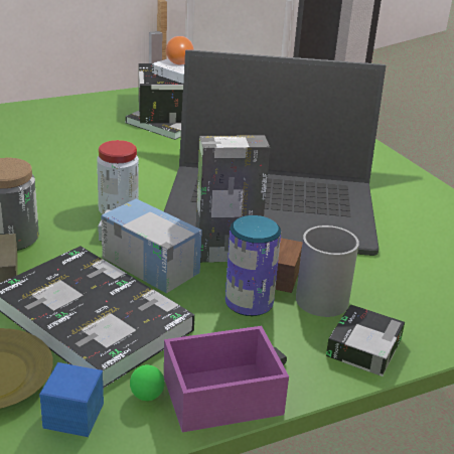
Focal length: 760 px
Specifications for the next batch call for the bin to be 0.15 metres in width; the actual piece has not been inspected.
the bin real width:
0.133 metres
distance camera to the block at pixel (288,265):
1.039 metres
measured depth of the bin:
0.91 metres
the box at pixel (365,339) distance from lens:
0.929 metres
